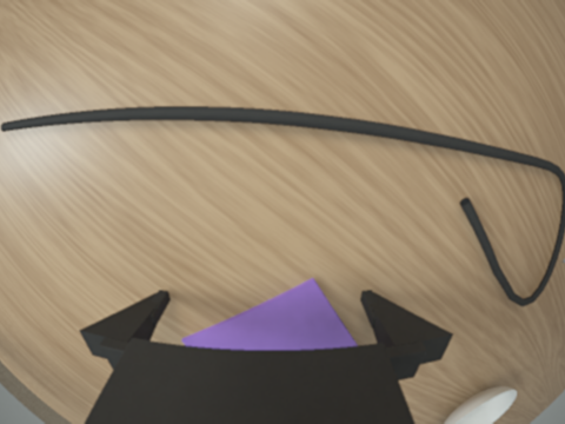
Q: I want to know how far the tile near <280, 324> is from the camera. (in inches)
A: 5.2 inches
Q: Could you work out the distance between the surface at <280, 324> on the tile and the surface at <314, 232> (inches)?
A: 2.1 inches
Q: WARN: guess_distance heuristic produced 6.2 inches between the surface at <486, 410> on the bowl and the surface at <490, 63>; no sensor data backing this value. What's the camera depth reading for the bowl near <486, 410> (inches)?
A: 6.7 inches
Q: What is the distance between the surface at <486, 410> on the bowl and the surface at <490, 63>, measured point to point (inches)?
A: 12.9 inches
